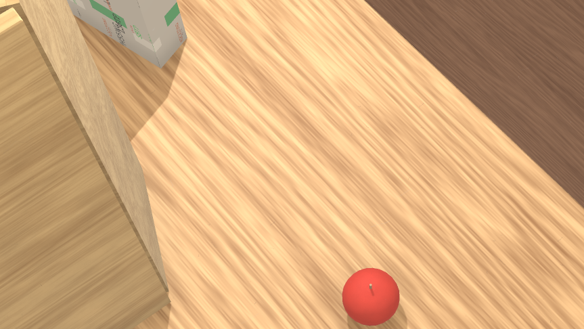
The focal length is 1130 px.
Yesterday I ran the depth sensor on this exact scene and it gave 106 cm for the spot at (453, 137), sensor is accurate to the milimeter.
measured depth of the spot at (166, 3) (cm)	106
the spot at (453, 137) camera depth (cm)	106
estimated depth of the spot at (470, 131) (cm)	106
